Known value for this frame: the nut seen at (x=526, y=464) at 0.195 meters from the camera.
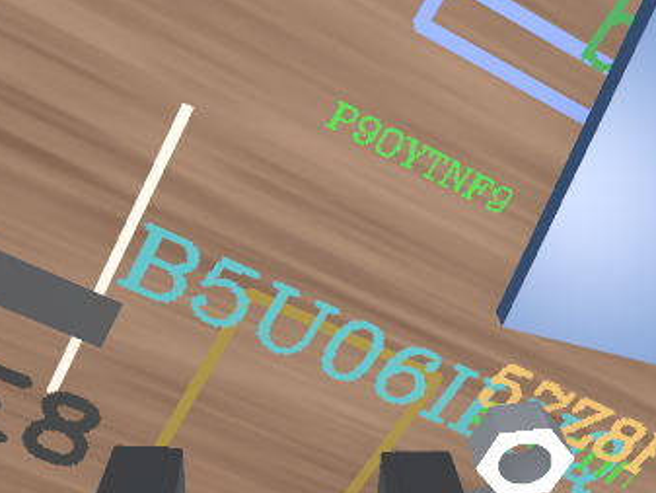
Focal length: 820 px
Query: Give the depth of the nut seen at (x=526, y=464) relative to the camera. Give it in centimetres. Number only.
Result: 19.5
